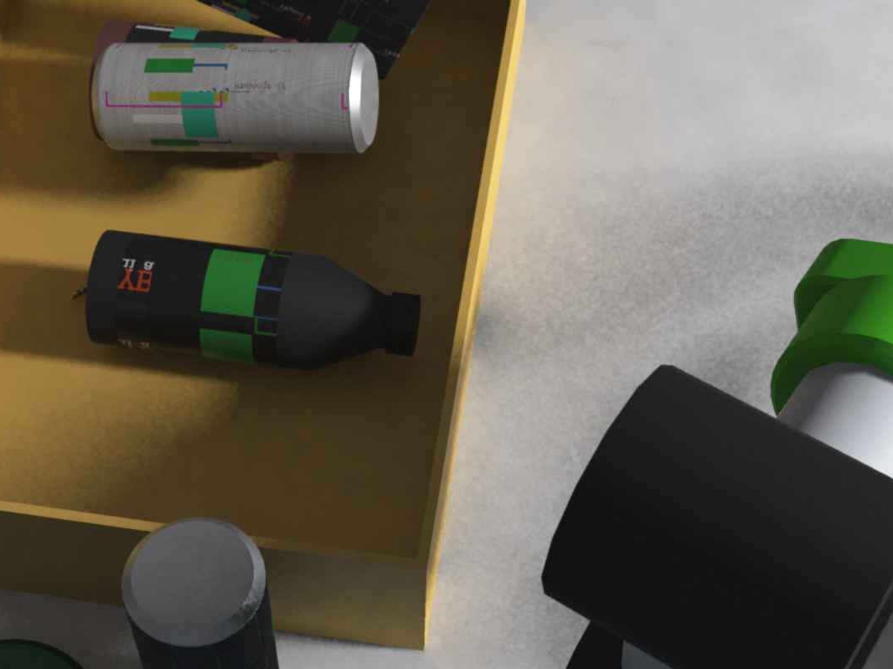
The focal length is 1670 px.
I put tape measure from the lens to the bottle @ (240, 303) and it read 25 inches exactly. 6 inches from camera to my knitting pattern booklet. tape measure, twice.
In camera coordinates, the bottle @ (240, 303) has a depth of 25 inches.
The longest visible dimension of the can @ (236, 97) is 4 inches.
